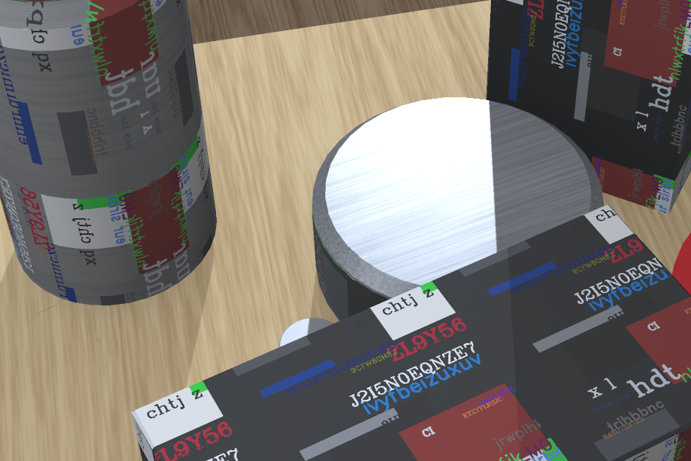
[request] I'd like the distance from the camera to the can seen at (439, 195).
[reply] Roughly 44.4cm from the viewpoint.
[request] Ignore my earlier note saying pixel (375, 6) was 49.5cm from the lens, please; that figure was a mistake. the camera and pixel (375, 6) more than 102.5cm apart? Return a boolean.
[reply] True
